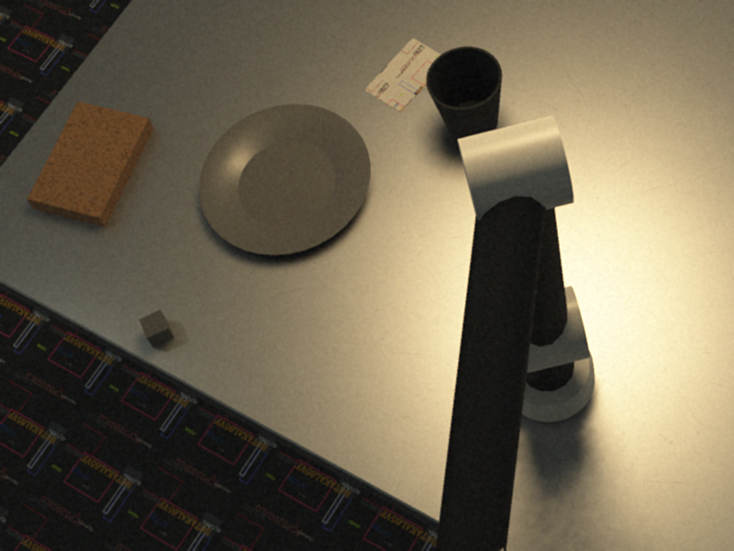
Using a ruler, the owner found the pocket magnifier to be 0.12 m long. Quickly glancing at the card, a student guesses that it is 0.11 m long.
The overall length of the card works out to 0.08 m.
